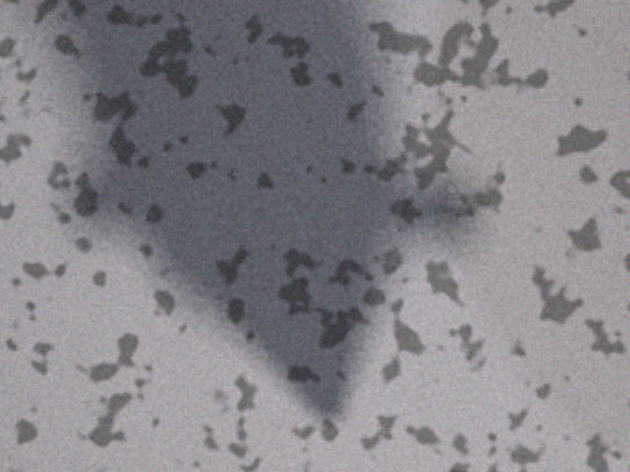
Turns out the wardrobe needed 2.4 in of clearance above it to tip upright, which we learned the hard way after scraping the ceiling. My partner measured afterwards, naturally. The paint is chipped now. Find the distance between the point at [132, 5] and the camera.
roughly 8.2 in
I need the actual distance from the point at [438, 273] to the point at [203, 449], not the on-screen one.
roughly 3 in
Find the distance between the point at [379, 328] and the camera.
roughly 7.8 in
